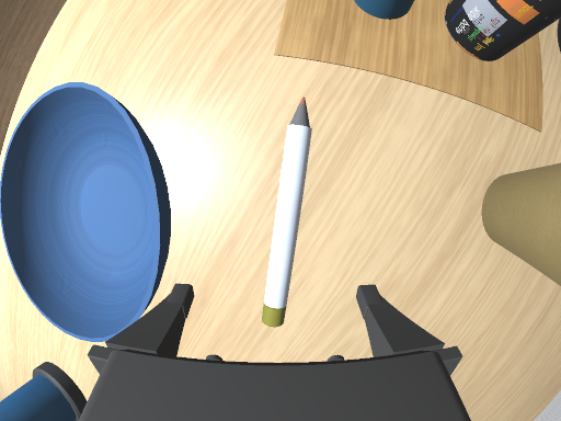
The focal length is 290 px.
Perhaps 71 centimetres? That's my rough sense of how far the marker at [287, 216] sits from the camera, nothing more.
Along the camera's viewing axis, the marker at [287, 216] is 16 centimetres out.
